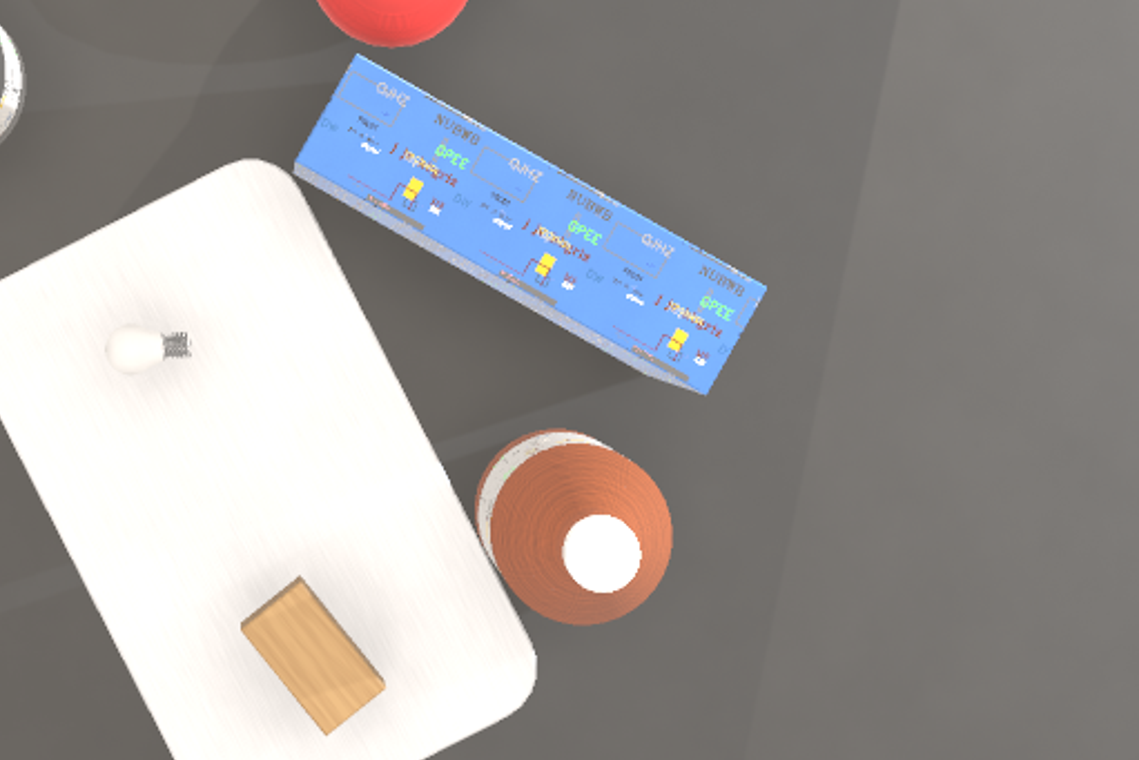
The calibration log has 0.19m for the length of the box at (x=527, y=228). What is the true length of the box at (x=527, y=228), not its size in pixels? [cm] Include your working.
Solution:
Physical size ≈ 19.0 cm (given)
No estimate is needed, so the answer is 19.0 cm.
